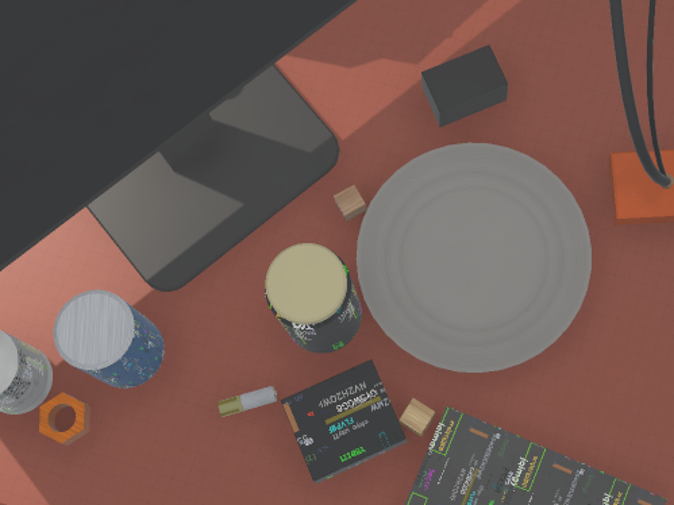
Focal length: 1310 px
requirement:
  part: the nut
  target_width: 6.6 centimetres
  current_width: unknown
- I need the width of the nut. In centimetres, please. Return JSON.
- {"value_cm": 4.8}
